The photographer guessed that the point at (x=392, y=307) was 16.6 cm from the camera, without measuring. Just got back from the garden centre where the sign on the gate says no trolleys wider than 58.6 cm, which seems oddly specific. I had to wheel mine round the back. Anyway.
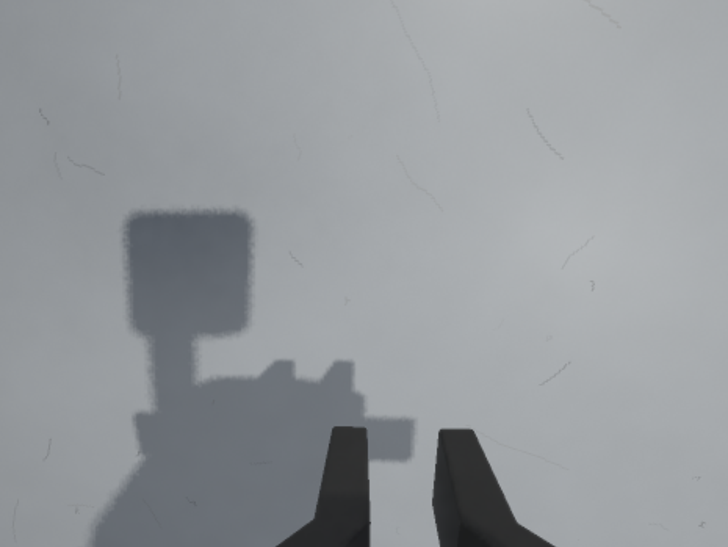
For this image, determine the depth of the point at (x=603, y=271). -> 16.2 cm
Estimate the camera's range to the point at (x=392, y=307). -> 16.8 cm
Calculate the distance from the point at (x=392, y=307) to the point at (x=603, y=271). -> 6.9 cm
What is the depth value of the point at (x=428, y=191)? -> 15.1 cm
